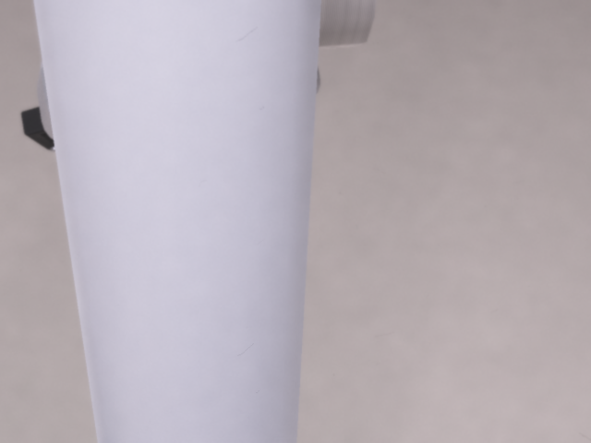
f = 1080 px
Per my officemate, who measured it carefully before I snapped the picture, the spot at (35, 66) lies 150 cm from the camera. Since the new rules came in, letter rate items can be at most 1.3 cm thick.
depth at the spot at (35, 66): 150 cm
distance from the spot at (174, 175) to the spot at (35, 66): 132.9 cm
